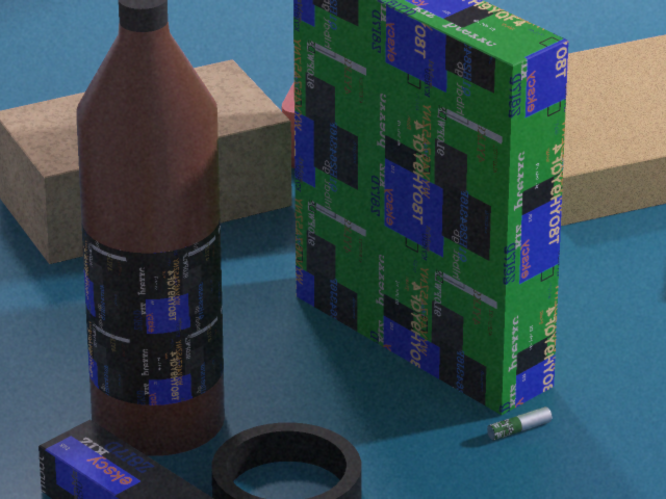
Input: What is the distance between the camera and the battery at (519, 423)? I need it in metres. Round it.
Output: 2.1
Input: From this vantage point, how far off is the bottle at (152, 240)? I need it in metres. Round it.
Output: 2
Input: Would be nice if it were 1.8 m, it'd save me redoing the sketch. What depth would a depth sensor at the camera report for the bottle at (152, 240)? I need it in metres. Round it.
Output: 2
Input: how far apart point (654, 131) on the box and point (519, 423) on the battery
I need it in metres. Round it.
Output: 0.4
